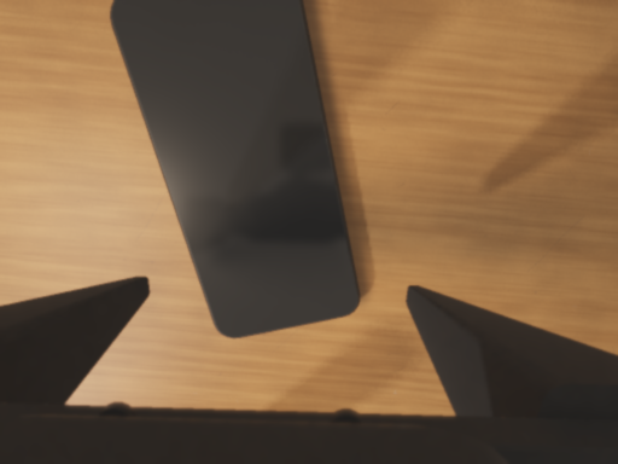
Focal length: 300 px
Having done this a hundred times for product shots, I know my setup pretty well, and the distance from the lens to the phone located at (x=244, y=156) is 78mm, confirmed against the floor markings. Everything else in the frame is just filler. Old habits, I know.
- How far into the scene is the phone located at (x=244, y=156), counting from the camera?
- 78mm
